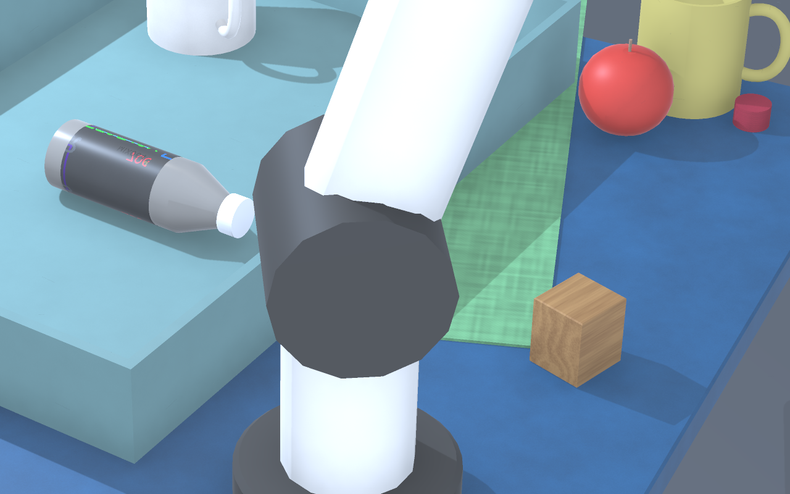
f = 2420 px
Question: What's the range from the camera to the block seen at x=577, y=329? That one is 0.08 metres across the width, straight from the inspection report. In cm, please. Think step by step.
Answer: True size ≈ 8.0 cm (given)
Opposite edges: (532, 325), (622, 334)
Apparent size = √((622 − 532)² + (334 − 325)²) = 90 px
Distance from the camera = focal length × true size ÷ apparent size = 2420 × 8.0 ÷ 90 = 215.1 cm
